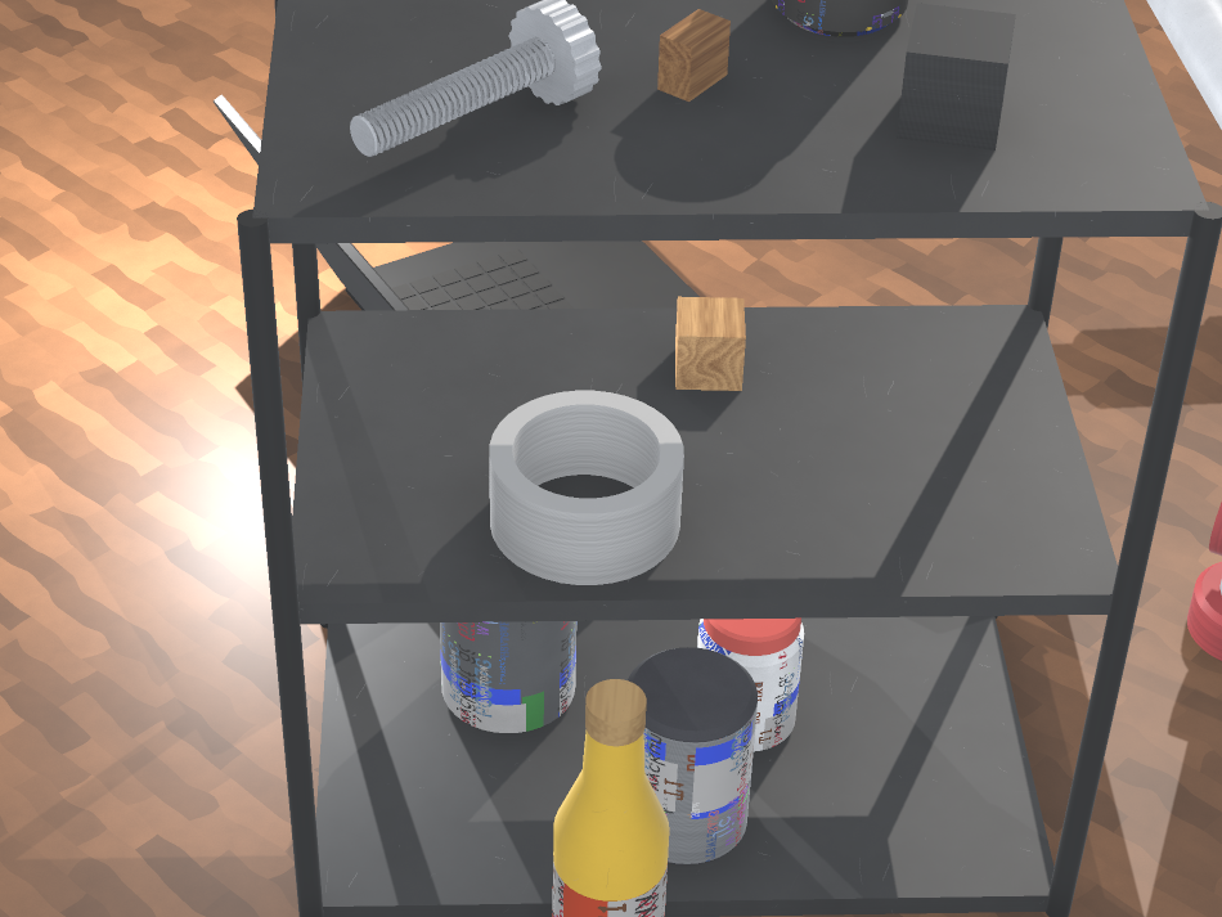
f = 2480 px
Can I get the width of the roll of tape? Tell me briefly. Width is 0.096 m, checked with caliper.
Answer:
For the roll of tape, the width is 0.096 m.
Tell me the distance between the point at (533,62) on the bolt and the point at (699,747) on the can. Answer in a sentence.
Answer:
A straight line from the point at (533,62) on the bolt to the point at (699,747) on the can would be 0.41 m long.
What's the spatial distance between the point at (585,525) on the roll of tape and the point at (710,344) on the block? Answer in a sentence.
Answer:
The vector from the point at (585,525) on the roll of tape to the point at (710,344) on the block has a length of 0.177 m.
